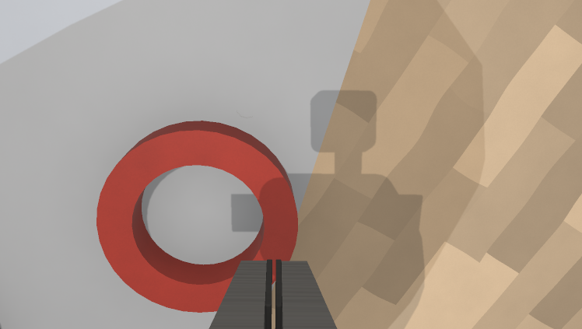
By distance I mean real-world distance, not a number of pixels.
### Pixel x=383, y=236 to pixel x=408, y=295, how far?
About 5 centimeters, straight-line.

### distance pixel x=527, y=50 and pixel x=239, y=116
About 17.3 centimeters, straight-line.

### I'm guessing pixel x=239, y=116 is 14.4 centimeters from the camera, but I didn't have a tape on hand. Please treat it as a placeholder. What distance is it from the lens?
Maybe 27.7 centimeters.

